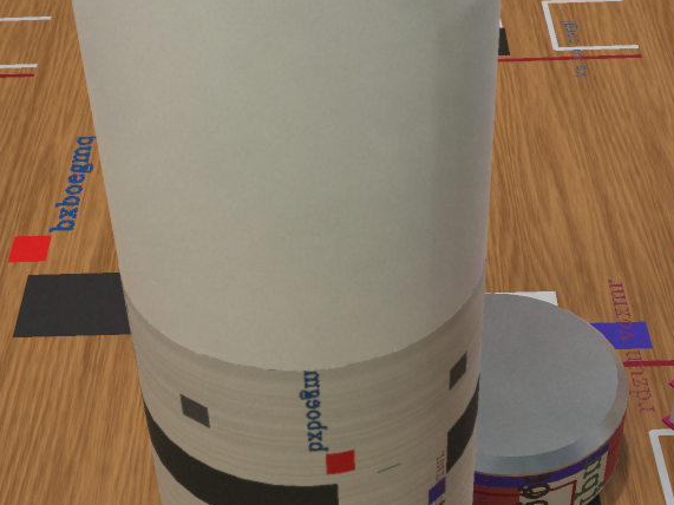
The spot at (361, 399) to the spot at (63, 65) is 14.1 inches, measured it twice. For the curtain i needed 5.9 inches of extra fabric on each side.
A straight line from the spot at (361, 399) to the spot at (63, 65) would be 14.1 inches long.
